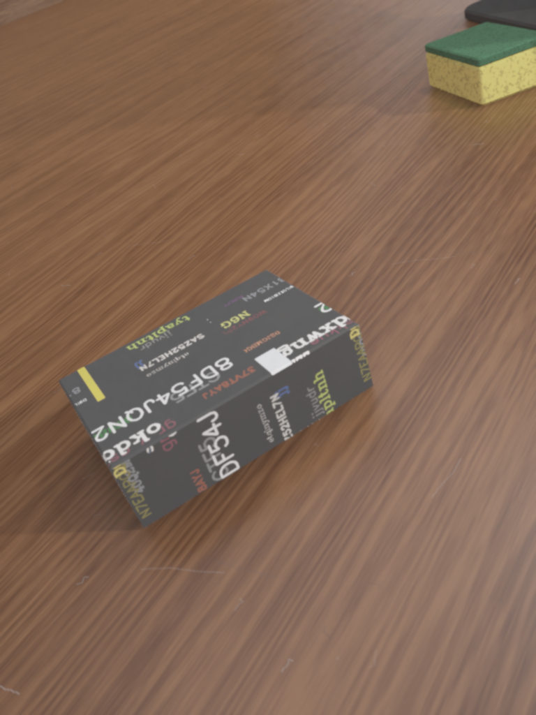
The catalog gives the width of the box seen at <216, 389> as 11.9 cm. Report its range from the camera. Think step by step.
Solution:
True size = 11.9 cm, as given
Opposite edges: (100, 454), (340, 313)
Size in the image = √((340 - 100)² + (454 - 313)²) = 278 px
Focal length ≈ 680 px
Distance from the camera = focal length · true size / size in the image = 680 · 11.9 / 278 = 29.1 cm
